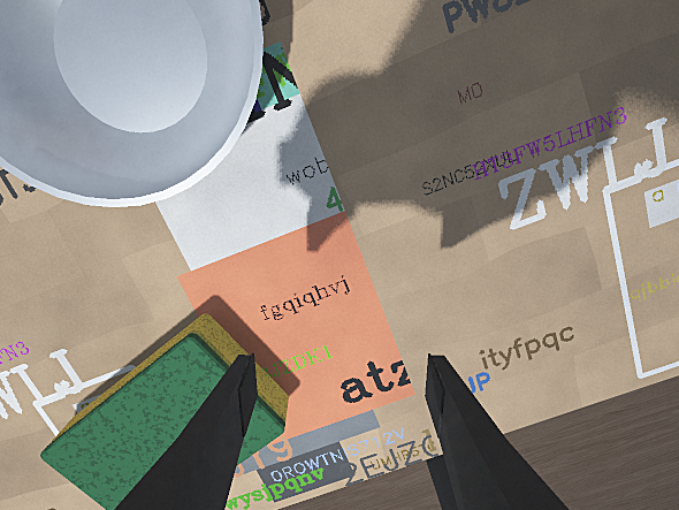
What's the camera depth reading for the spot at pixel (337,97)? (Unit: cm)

17.7 cm.

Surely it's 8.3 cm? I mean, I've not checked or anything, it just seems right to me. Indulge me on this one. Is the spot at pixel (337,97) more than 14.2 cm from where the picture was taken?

Yes.

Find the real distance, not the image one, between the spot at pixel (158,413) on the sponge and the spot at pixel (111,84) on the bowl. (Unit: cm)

14.7 cm.

